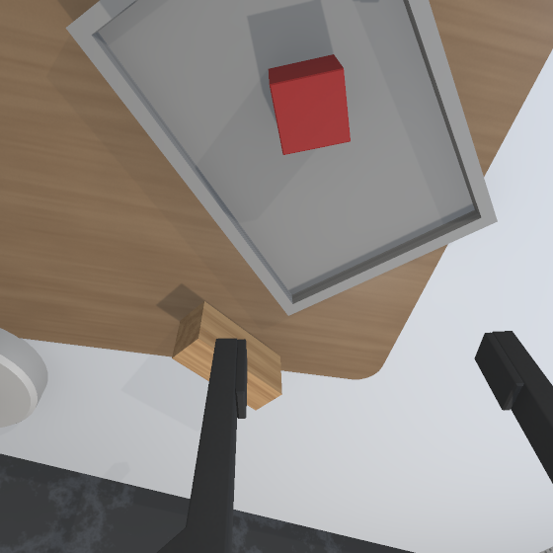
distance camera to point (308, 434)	0.35 meters
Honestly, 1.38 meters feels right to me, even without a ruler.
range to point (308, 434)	0.35 meters
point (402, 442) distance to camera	0.361 meters
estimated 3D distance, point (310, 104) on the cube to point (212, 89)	0.049 meters
